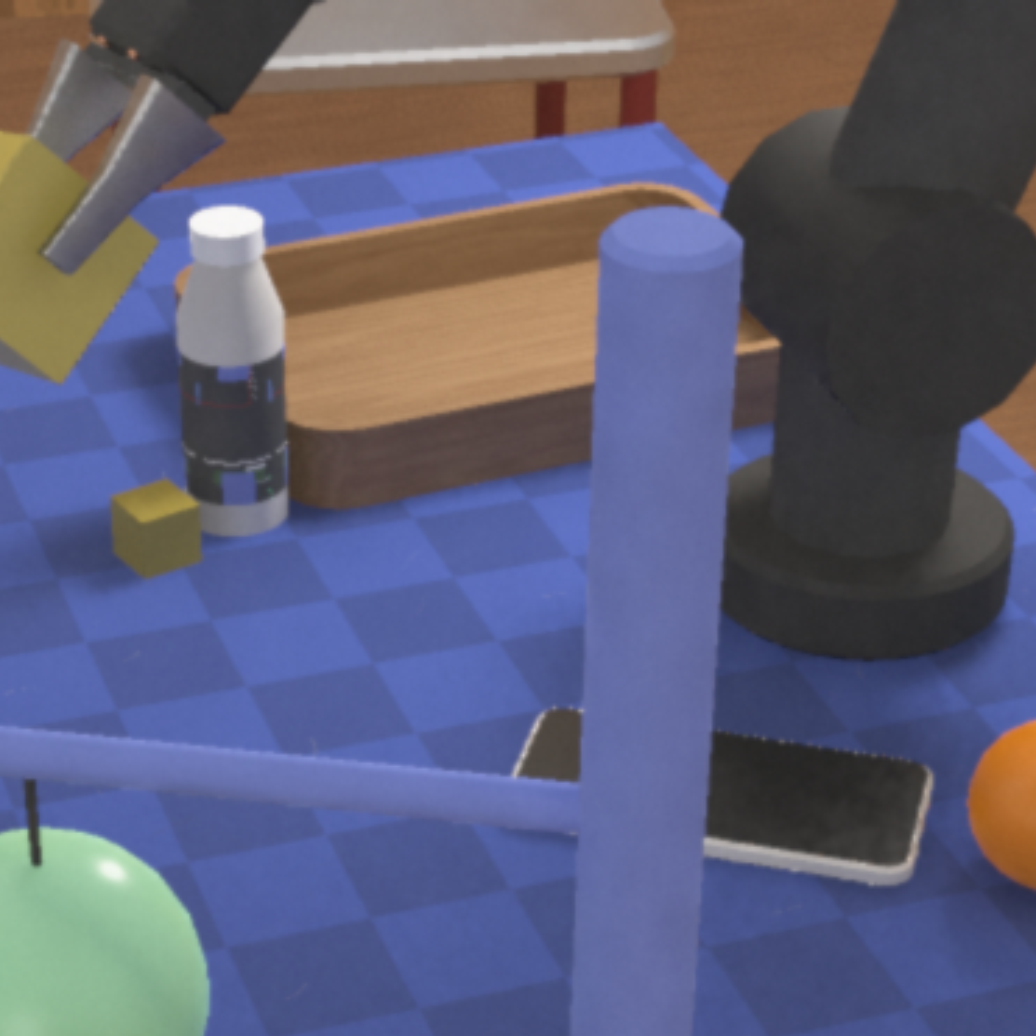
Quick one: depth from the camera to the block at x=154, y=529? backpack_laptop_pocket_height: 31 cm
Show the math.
Physical size ≈ 4.1 cm
Edge pixels: (112, 543), (199, 514)
Apparent size = √((199 − 112)² + (543 − 514)²) = 92 px
Focal length ≈ 2960 px
Distance from the camera = focal length × physical size ÷ apparent size = 2960 × 4.1 ÷ 92 = 131.9 cm
